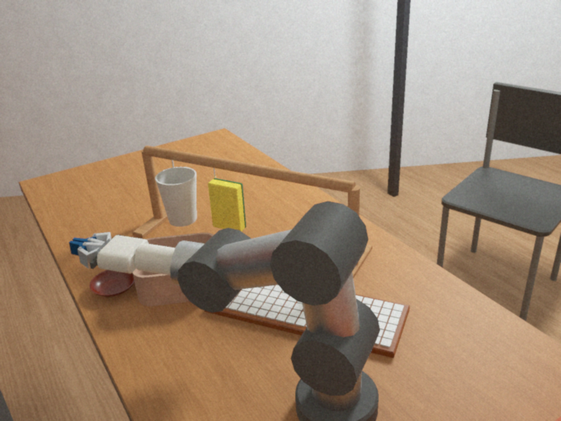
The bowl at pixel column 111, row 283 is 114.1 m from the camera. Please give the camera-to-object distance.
It looks closer to 114.1 centimetres, so I'd double-check that 114.1 m.
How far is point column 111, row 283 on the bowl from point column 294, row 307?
Approximately 38.8 centimetres
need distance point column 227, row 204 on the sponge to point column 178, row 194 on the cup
Approximately 10.7 centimetres
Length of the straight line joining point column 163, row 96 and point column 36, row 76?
Approximately 71.6 centimetres
